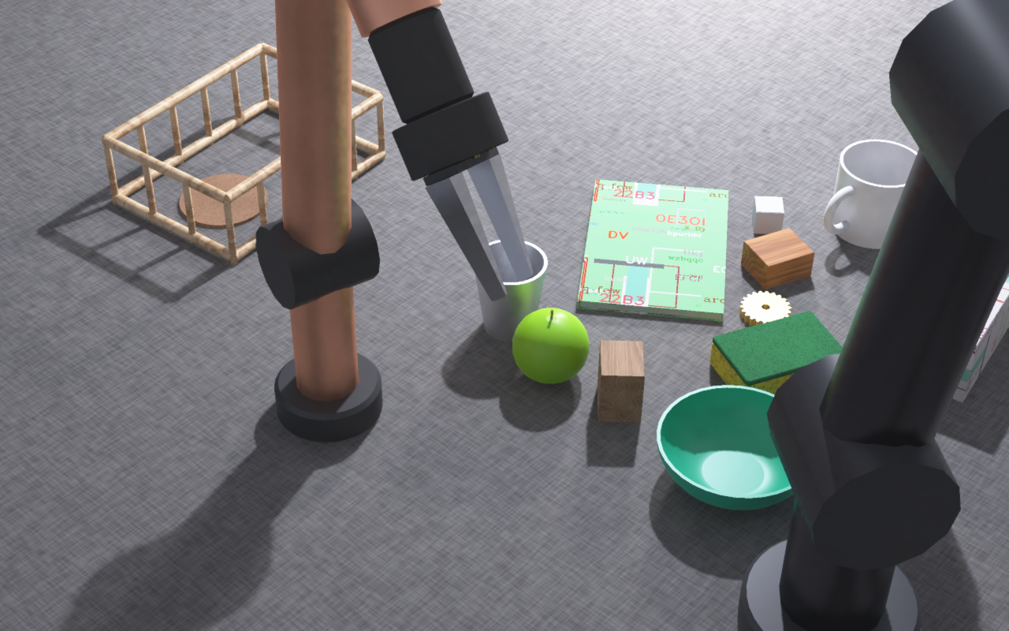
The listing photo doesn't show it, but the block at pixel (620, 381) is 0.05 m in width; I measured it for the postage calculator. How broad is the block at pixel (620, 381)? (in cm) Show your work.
Actual size = 5.0 cm, as given
Answer: 5.0 cm
